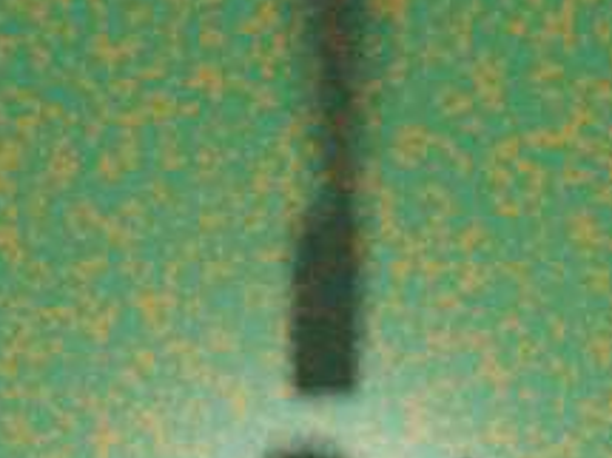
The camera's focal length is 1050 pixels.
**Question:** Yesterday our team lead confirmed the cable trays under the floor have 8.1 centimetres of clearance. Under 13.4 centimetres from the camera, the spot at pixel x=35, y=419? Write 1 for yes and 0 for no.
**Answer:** 0

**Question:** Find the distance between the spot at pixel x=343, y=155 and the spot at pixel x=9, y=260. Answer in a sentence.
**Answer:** It comes to 5.9 centimetres.

